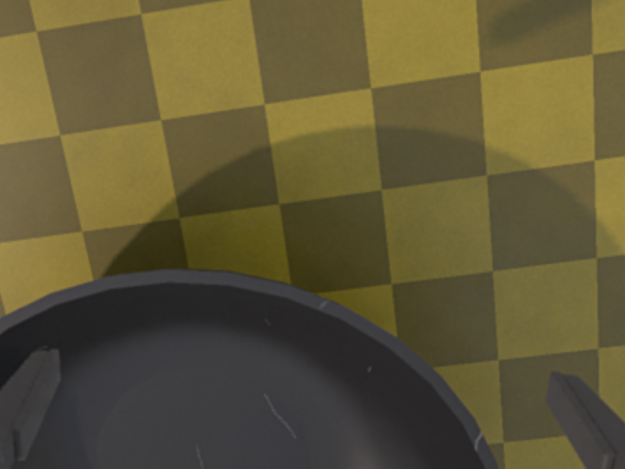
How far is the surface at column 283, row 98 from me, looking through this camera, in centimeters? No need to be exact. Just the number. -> 21
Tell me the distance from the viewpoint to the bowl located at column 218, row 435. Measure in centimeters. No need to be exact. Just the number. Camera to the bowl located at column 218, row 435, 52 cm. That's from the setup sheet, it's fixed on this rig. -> 52
